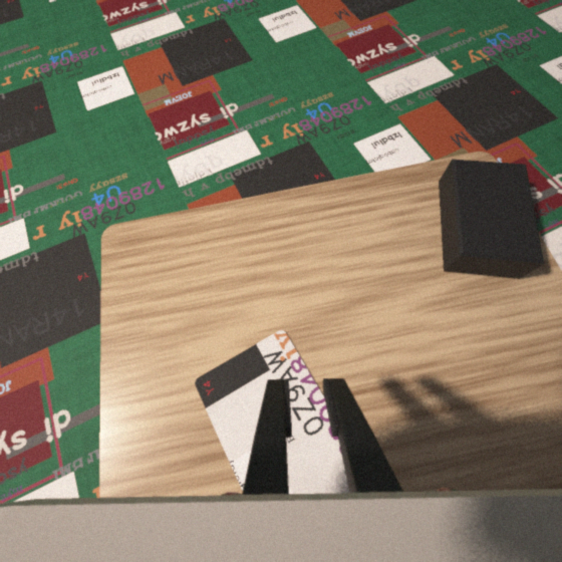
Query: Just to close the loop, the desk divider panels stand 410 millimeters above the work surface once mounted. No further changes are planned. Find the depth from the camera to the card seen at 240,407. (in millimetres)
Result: 162 mm
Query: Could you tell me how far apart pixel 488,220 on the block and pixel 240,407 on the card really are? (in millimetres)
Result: 161 mm
